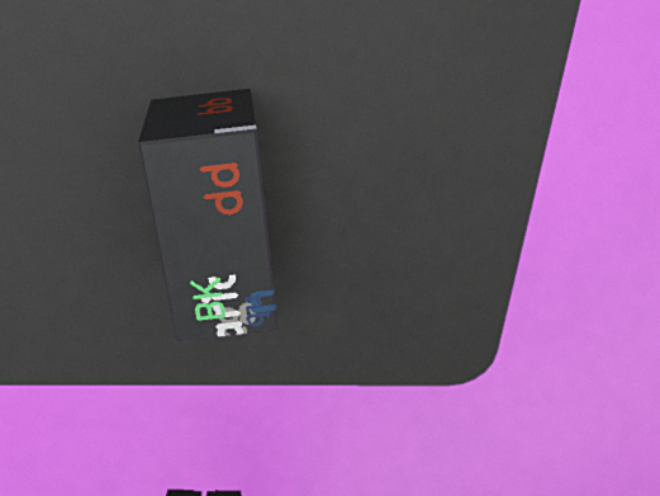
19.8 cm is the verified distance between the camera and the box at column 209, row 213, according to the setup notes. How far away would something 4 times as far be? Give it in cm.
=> 79.2 cm
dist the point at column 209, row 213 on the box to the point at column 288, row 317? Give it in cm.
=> approximately 8.1 cm
